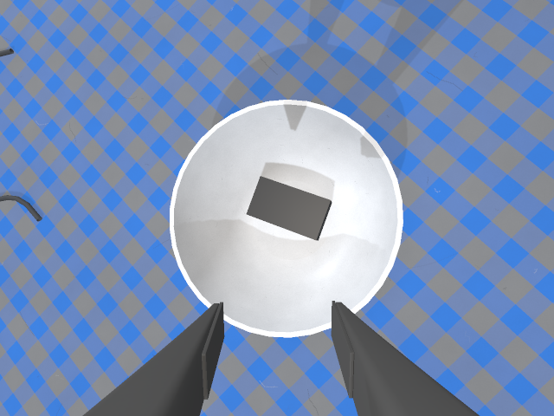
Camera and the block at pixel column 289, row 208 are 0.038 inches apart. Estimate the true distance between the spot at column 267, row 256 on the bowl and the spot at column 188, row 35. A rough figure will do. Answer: 8 inches
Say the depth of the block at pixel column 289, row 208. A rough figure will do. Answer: That 0.038 inches doesn't fit this picture. I'd estimate 10 inches.
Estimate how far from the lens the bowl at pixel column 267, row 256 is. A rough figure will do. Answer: 10 inches
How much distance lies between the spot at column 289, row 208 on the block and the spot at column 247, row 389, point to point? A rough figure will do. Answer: 5 inches
